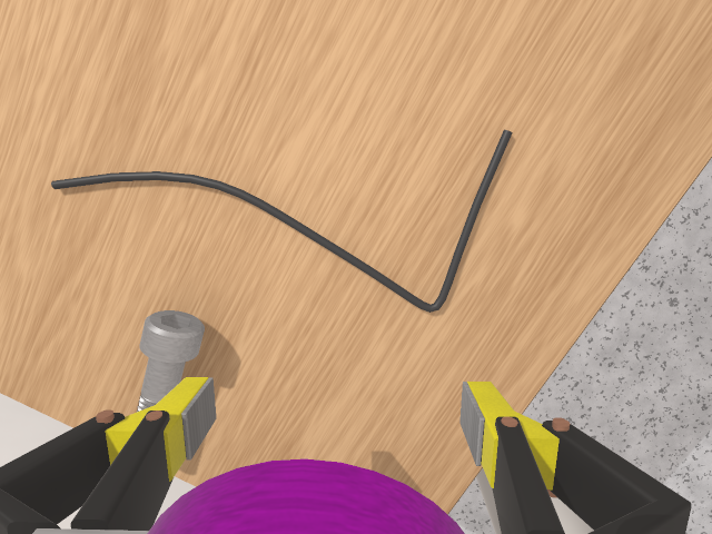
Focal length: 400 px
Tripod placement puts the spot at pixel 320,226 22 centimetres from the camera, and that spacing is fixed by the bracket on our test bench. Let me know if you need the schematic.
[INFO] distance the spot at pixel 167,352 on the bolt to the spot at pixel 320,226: 10.2 centimetres
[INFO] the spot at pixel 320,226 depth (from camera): 22 centimetres
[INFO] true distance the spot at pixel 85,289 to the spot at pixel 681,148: 33 centimetres
